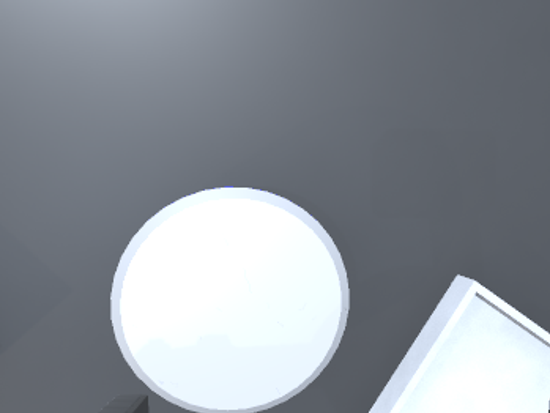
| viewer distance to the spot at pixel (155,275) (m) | 0.17 |
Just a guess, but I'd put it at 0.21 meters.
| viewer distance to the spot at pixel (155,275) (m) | 0.17 |
